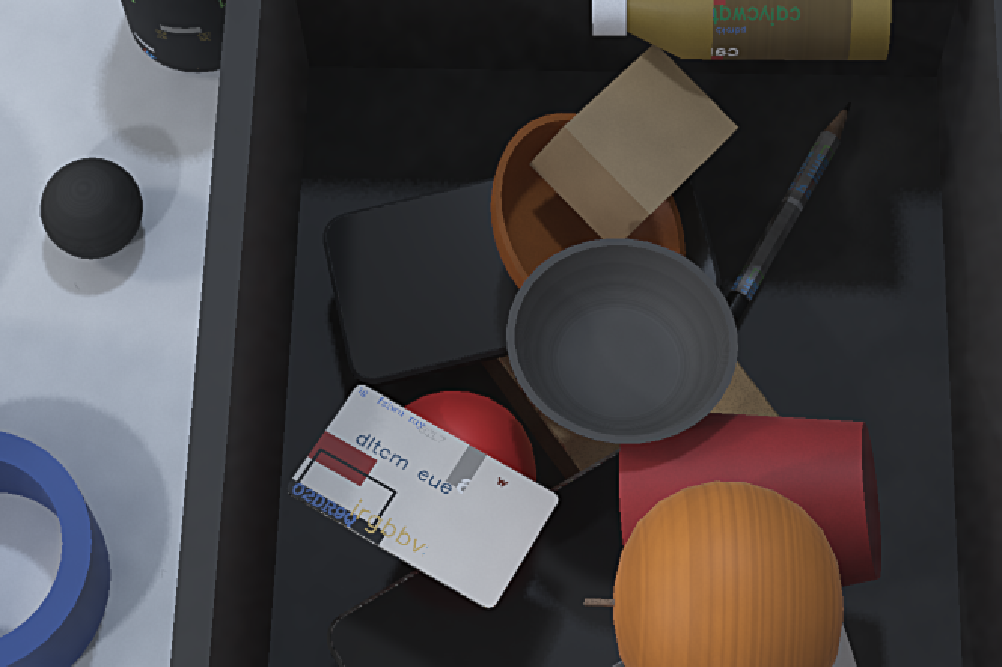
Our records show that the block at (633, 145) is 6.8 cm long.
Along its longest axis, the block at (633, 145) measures 6.8 cm.
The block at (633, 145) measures 4.6 cm across.
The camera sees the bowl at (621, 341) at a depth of 100.5 cm.
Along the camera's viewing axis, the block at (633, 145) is 103.5 cm out.
